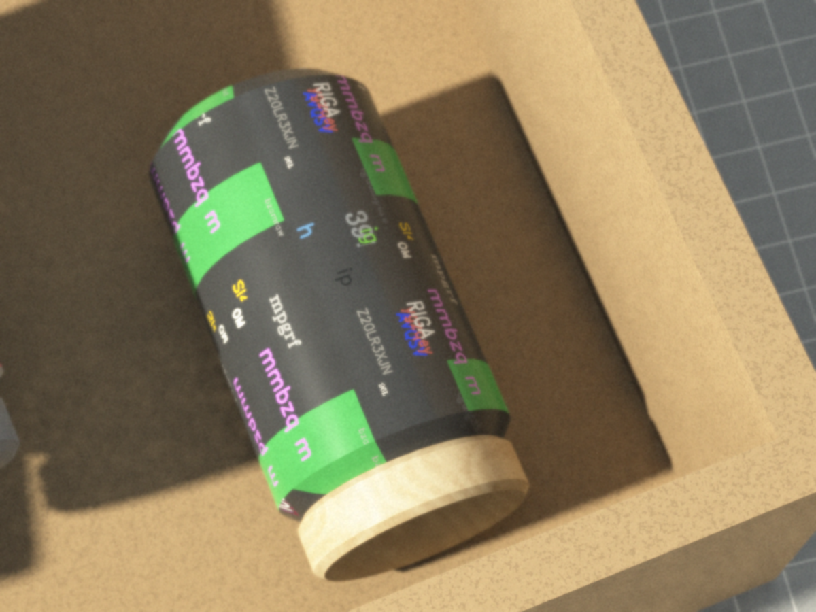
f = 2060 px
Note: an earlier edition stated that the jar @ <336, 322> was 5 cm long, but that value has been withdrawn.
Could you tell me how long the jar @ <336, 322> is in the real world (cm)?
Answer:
13.2 cm
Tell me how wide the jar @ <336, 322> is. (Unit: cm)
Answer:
6.2 cm
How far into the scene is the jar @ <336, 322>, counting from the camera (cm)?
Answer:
50.5 cm
